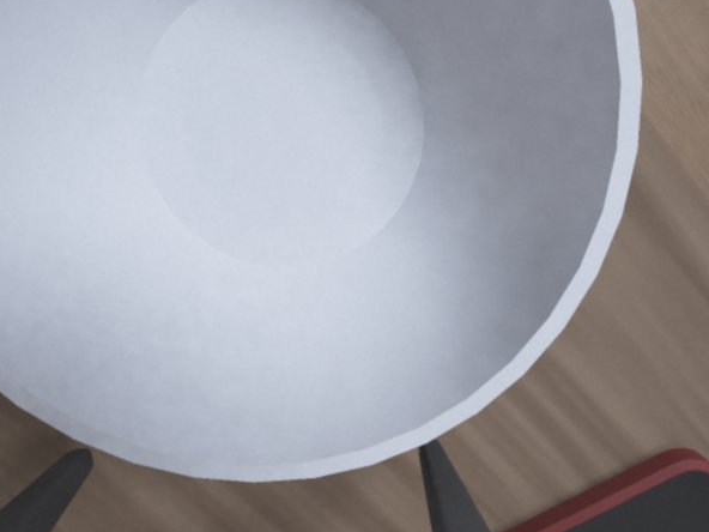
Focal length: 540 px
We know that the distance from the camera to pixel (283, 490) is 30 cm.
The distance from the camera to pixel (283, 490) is 30 cm.
